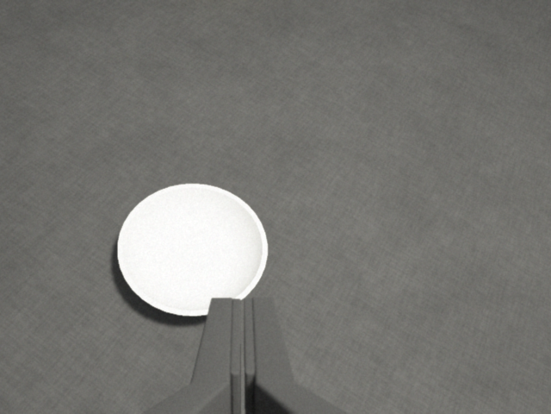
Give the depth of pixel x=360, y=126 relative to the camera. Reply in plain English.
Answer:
It's roughly 0.406 m from the lens.
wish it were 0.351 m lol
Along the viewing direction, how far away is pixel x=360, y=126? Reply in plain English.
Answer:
The depth is 0.406 m.
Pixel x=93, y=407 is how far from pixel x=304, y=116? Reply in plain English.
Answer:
Approximately 0.272 m.
